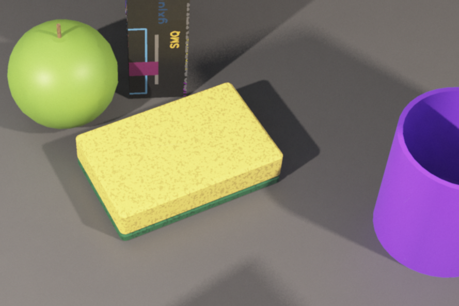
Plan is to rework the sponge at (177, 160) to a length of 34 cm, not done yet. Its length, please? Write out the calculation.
Distance from the camera ≈ 65.3 cm
Endpoints: (94, 191), (262, 126)
Span in pixels = sqrt((262 - 94)^2 + (191 - 126)^2) = 180 px
Focal length ≈ 1050 px
Real span = distance from the camera * span in pixels / focal length = 65.3 * 180 / 1050 = 11.2 cm
